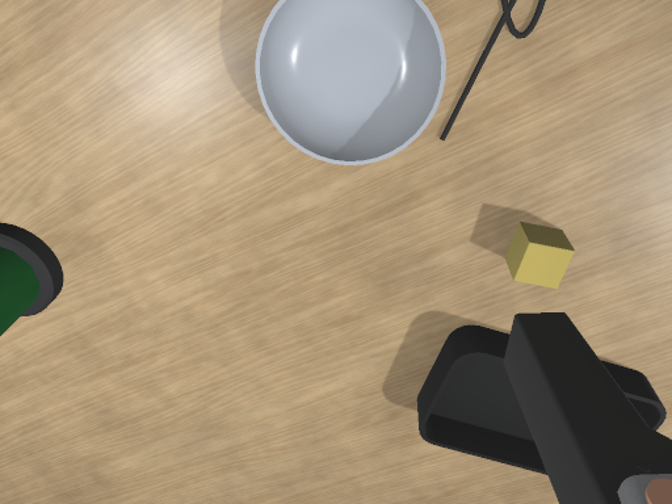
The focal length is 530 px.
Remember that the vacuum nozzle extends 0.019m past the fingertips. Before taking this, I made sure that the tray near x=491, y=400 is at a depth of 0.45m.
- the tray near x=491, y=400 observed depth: 0.45m
